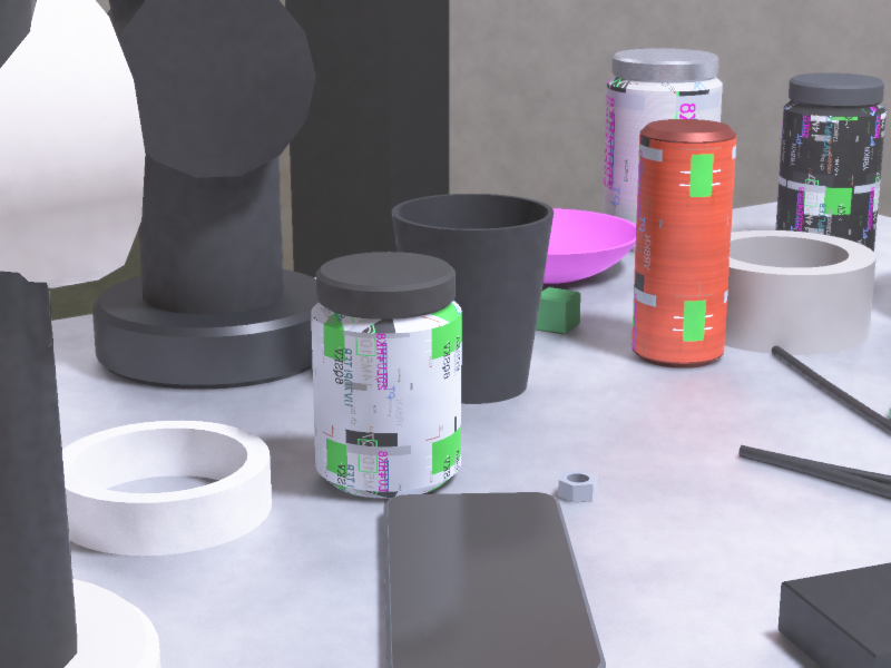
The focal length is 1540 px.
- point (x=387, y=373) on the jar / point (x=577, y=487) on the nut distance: 101 millimeters
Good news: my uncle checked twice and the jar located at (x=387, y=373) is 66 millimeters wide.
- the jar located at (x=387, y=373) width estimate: 66 millimeters
